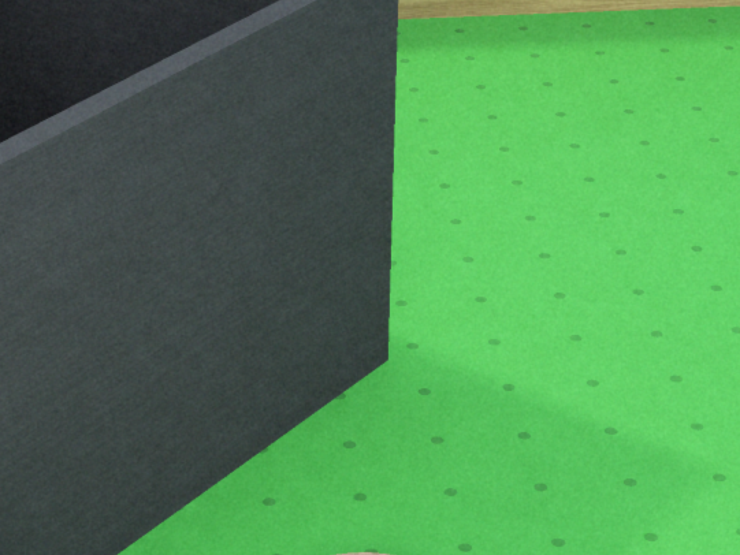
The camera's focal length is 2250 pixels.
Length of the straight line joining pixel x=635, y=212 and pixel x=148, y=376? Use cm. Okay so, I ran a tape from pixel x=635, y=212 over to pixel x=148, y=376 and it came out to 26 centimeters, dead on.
26 cm

